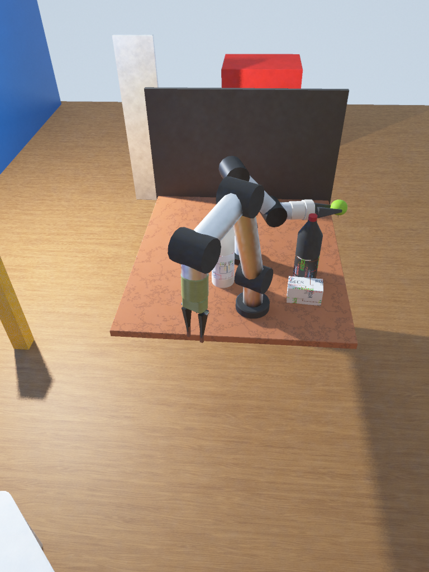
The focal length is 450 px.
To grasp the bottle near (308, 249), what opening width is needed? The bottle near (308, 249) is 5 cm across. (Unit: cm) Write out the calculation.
Actual span ≈ 5.0 cm (as stated)
So the width is 5.0 cm.
